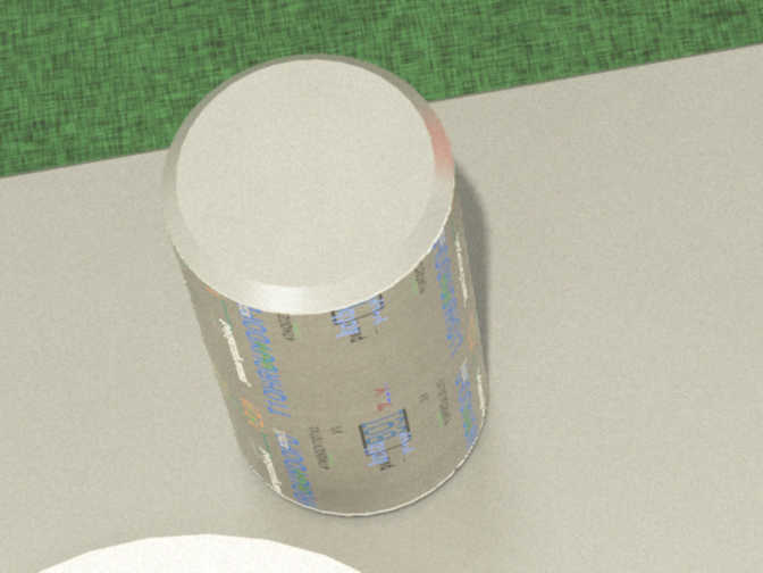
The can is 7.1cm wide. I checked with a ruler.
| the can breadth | 7.1cm |
